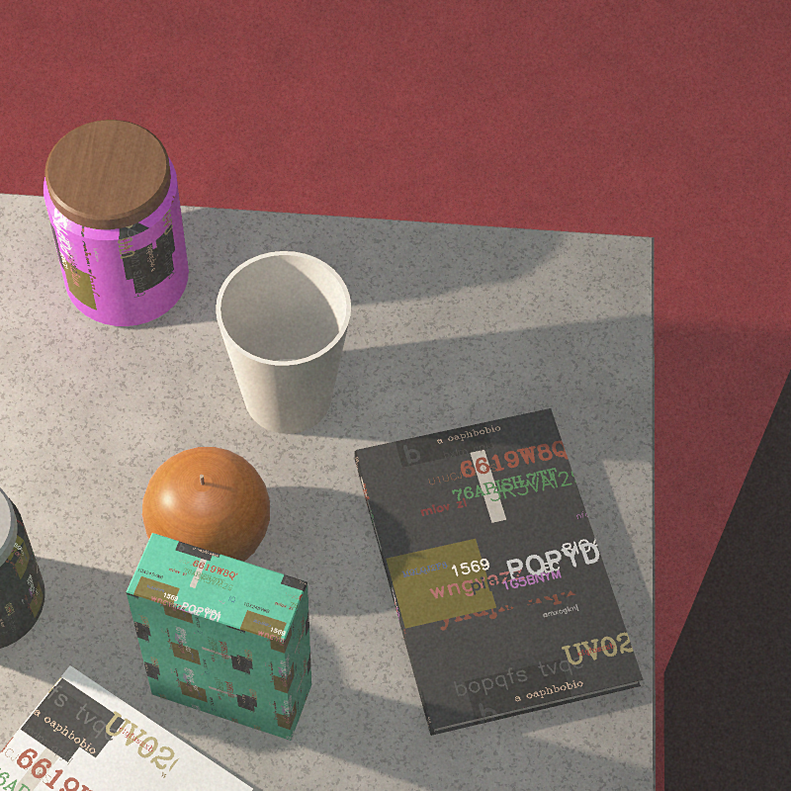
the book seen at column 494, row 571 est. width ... 139 mm
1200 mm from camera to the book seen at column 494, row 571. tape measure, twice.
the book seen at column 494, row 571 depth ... 1200 mm
